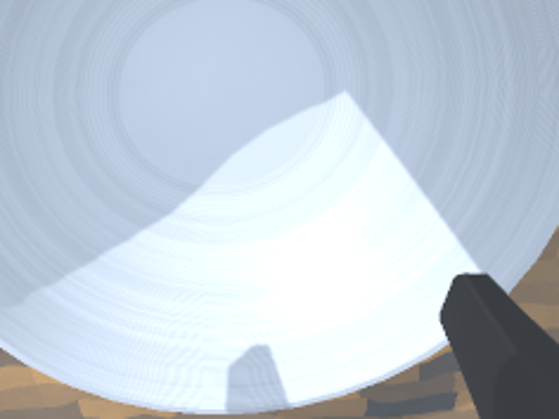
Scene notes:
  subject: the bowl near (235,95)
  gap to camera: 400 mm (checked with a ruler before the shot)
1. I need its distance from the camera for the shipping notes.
400 mm
